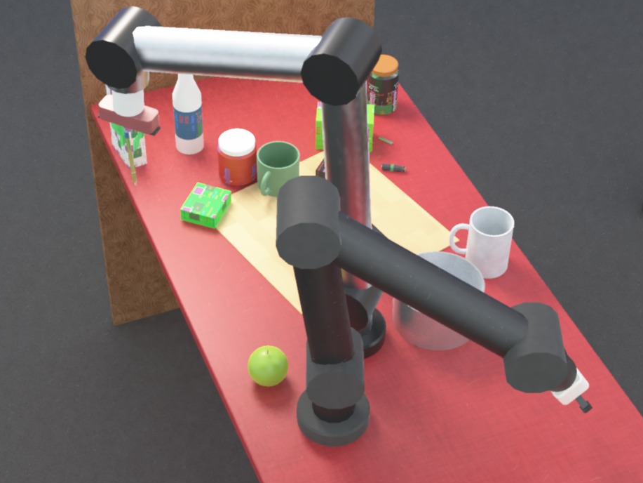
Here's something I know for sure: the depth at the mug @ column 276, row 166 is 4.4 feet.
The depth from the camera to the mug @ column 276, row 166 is 4.4 feet.
